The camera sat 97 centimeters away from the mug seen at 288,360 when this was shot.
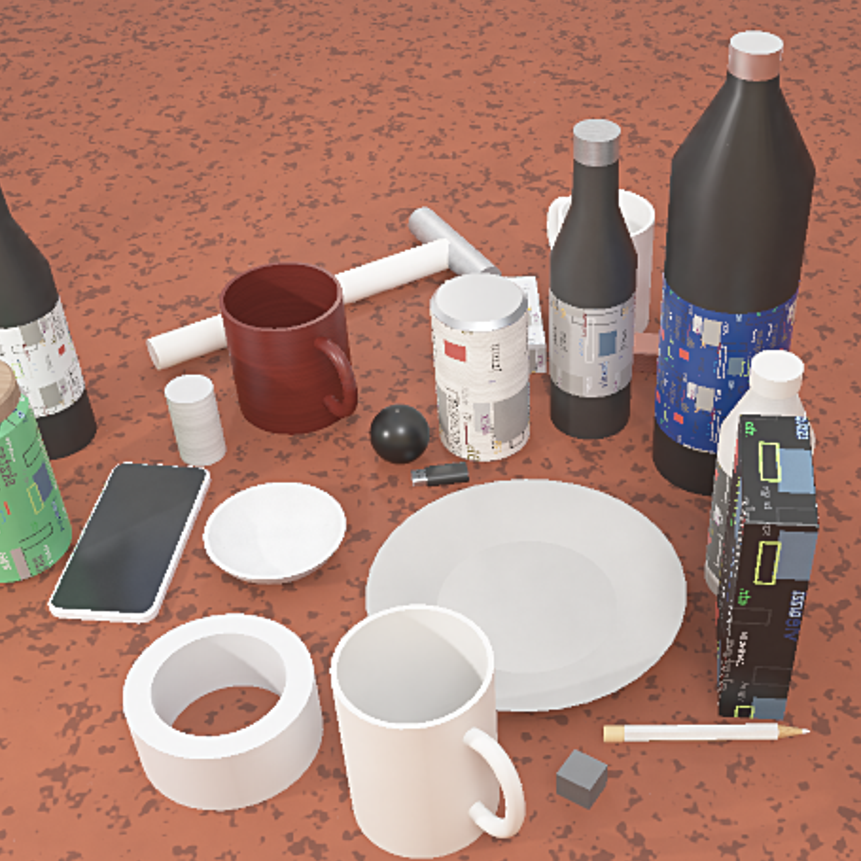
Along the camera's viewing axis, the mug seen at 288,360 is 97 centimeters out.
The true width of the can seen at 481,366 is 6 centimeters.
